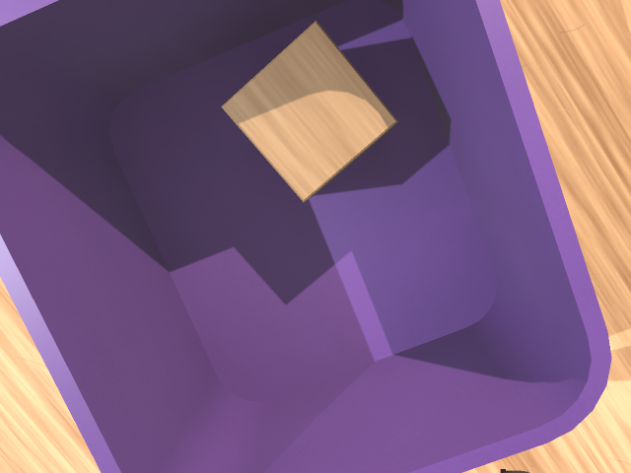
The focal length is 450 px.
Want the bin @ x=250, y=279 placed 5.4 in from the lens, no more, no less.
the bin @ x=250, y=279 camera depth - 6 in
